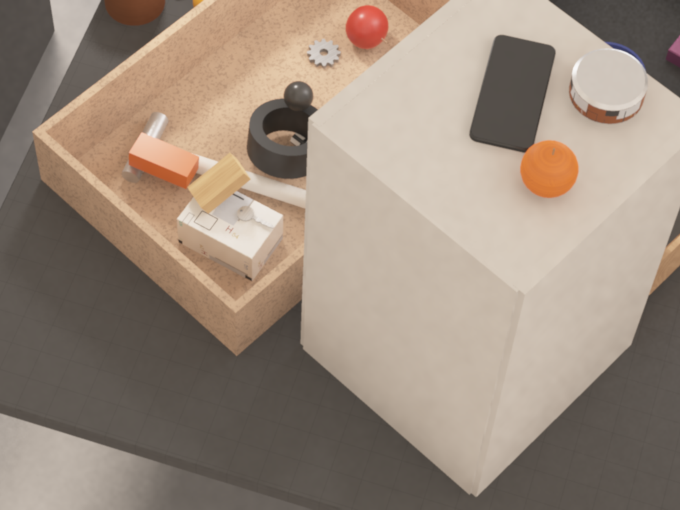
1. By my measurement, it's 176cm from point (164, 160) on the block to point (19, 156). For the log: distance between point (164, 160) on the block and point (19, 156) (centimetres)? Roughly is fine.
176
